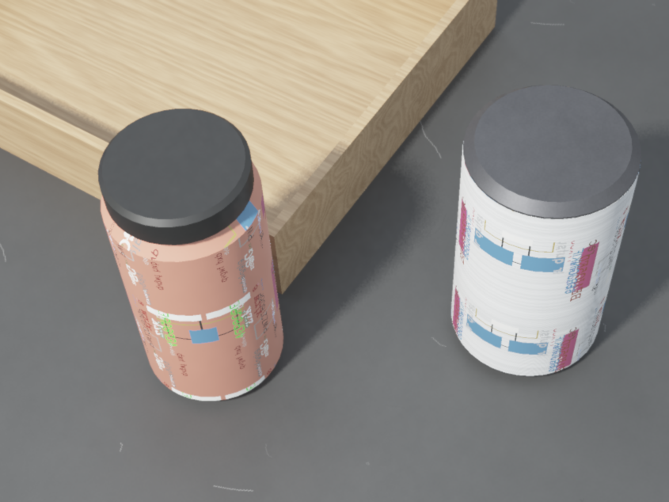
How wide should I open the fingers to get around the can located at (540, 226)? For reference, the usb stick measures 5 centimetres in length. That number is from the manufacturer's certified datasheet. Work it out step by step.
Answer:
Depth ≈ 47.4 cm
Edges: (458, 209), (618, 250)
Size in pixels = √((618 - 458)² + (250 - 209)²) = 165 px
Focal length ≈ 1210 px
True size = depth × size in pixels / focal length = 47.4 × 165 / 1210 = 6.5 cm
